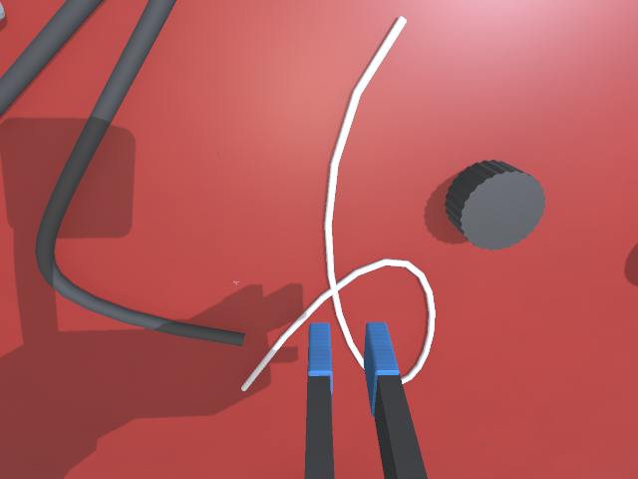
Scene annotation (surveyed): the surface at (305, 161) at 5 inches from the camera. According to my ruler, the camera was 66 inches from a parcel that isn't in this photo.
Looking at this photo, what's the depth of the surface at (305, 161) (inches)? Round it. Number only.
5
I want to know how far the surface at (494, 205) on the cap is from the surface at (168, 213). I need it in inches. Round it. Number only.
5
